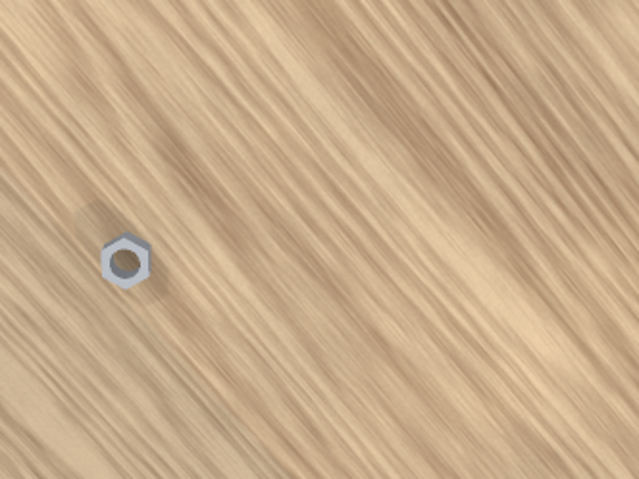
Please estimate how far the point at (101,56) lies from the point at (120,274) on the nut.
4.5 centimetres
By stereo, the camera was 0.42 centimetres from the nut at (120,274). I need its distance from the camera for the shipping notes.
About 20.8 centimetres, going by the photo. Is 0.42 centimetres a typo?
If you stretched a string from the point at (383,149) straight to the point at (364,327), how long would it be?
3.9 centimetres
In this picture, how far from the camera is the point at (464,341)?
21.8 centimetres
